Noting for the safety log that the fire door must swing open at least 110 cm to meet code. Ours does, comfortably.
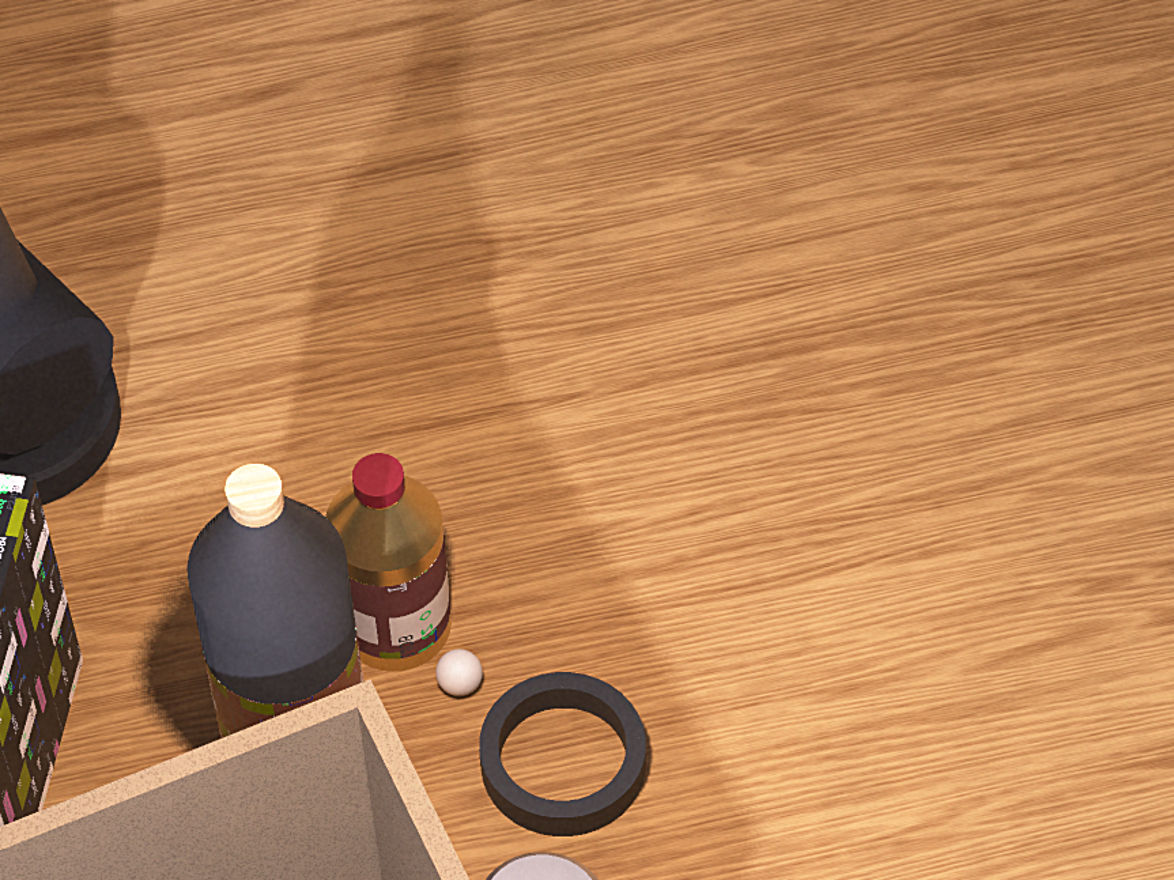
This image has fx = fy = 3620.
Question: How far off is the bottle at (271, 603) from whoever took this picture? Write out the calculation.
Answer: Real size ≈ 8.5 cm
Opposite edges: (195, 609), (348, 577)
Size in pixels = √((348 - 195)² + (609 - 577)²) = 156 px
Distance = focal length × real size / size in pixels = 3620 × 8.5 / 156 = 197.2 cm
